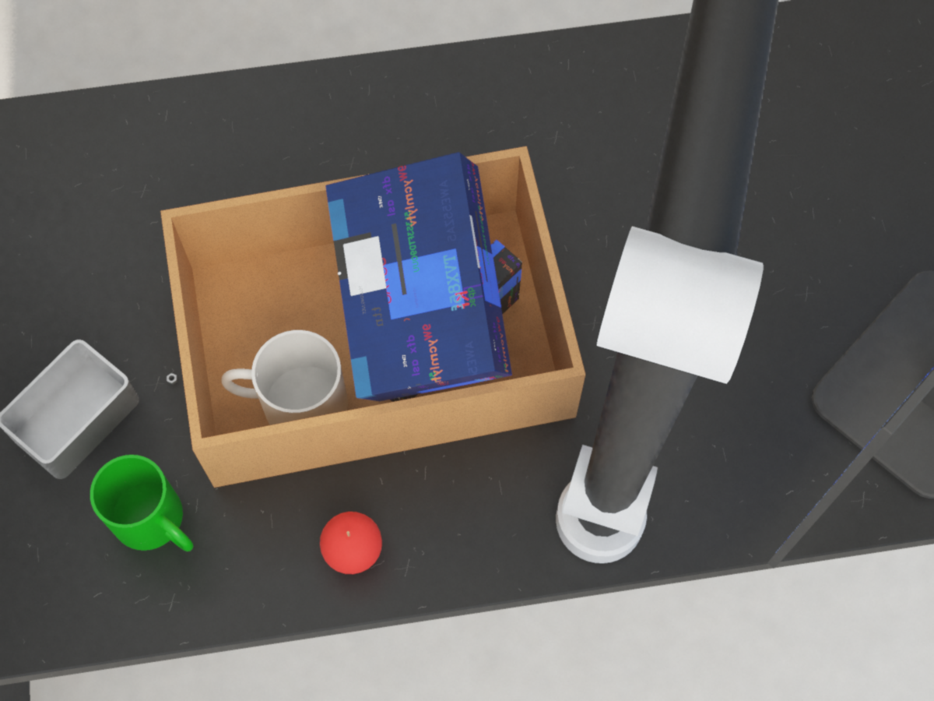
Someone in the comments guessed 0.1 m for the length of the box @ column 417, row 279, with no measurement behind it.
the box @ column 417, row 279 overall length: 0.2 m
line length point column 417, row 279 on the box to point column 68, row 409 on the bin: 0.4 m
